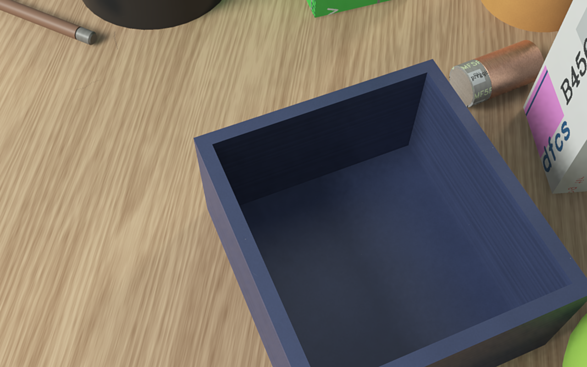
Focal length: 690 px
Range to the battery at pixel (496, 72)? 402 millimeters.
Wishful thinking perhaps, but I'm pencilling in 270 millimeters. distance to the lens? 402 millimeters.
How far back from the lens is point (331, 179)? 387 millimeters.
